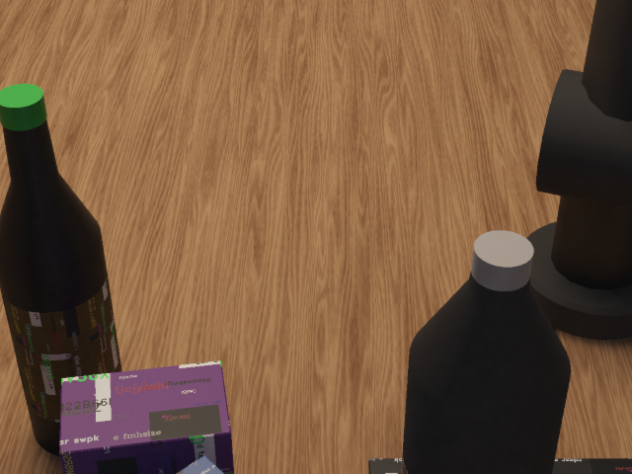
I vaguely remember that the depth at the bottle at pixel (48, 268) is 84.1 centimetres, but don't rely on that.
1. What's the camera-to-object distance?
Its depth is about 75.1 centimetres.
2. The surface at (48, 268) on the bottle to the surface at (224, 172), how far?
It comes to 43.9 centimetres.
